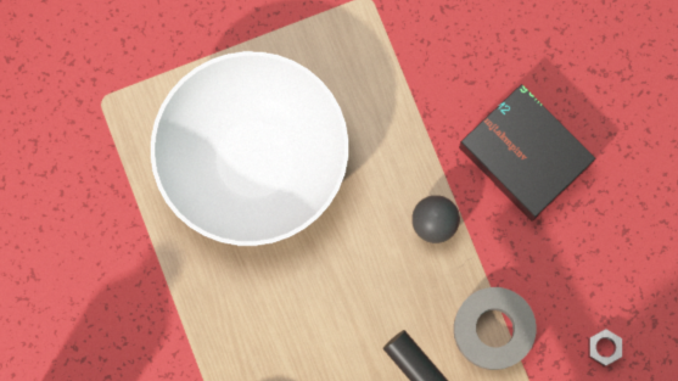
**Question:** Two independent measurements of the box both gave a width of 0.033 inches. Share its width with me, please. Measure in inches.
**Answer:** I think there's been a mix-up: it looks like 3.5 inches, not 0.033 inches.

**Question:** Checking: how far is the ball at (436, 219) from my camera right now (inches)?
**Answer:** around 45.5 inches

